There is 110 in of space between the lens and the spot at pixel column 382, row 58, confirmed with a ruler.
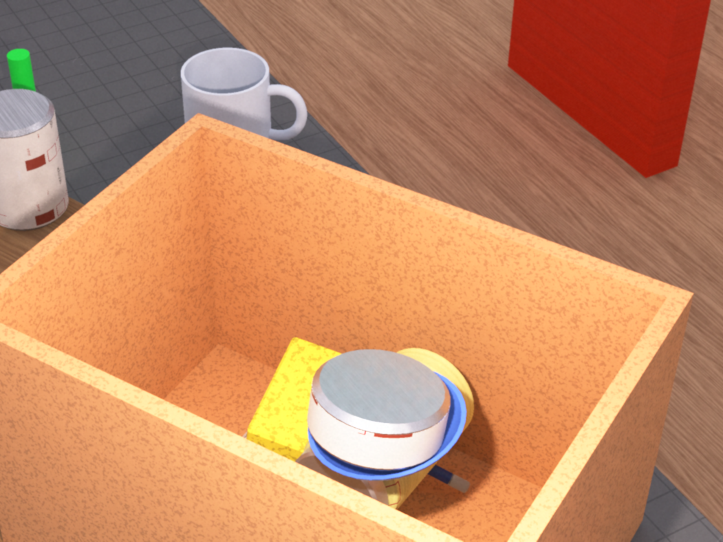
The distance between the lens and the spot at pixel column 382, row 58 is 110 in.
